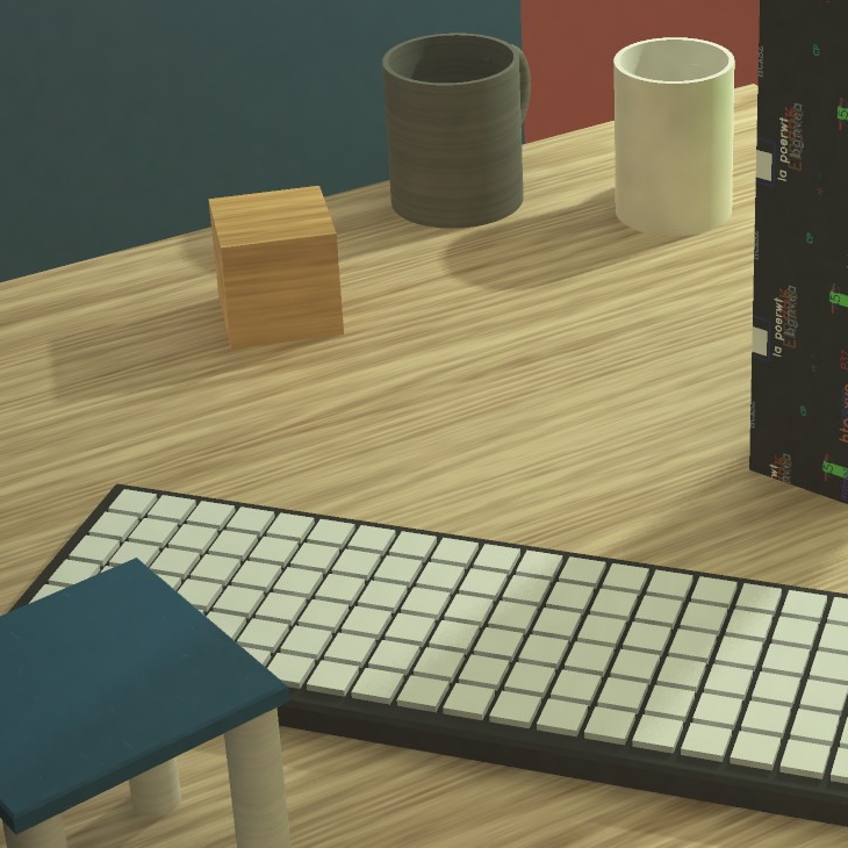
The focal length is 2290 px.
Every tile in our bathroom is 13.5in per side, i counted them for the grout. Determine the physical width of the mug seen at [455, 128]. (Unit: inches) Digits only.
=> 3
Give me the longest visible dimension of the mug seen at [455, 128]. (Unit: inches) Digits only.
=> 4.5
